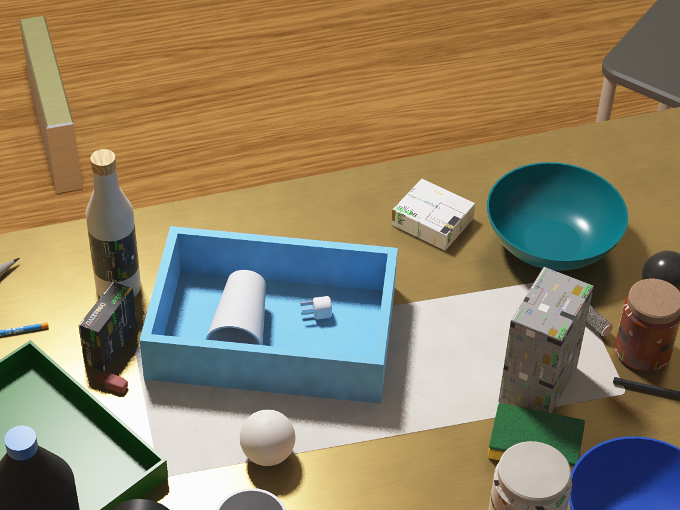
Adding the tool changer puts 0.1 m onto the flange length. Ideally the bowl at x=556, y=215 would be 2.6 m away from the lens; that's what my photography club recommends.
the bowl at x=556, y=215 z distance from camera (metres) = 2.1
